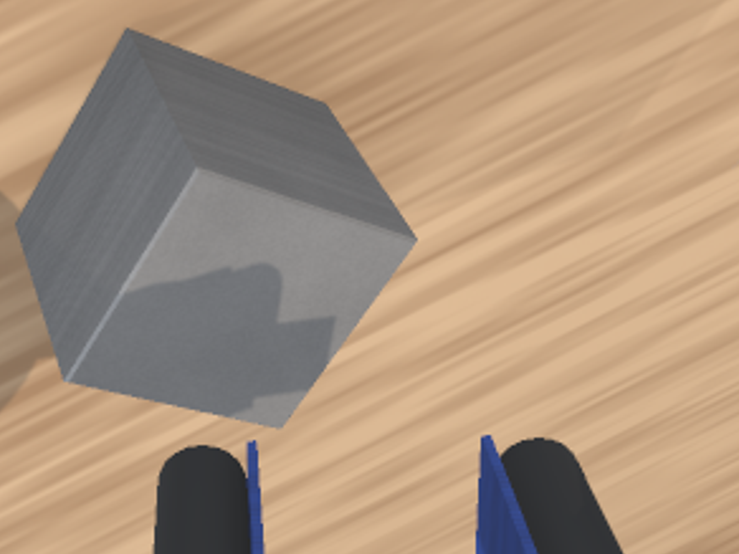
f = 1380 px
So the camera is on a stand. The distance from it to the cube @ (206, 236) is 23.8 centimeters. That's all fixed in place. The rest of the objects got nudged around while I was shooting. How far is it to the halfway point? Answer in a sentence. It works out to 11.9 centimeters.
